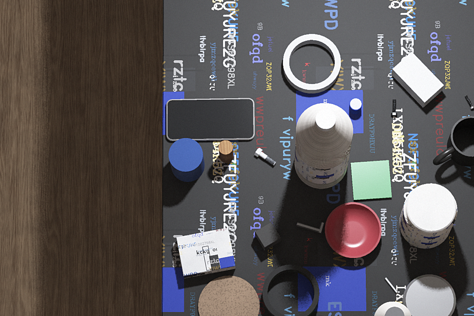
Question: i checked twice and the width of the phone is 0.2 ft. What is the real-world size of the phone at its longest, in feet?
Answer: 0.4 ft

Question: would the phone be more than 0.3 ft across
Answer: No

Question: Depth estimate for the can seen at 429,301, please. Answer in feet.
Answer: 9.2 ft

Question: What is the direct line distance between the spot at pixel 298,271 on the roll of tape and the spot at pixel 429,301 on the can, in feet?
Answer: 0.6 ft

